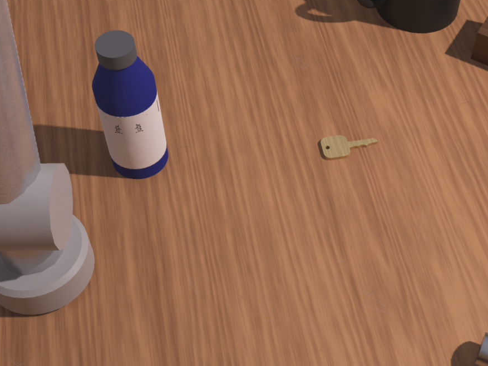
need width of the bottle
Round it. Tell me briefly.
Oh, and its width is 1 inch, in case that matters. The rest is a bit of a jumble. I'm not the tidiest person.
1 inch, as you mentioned.
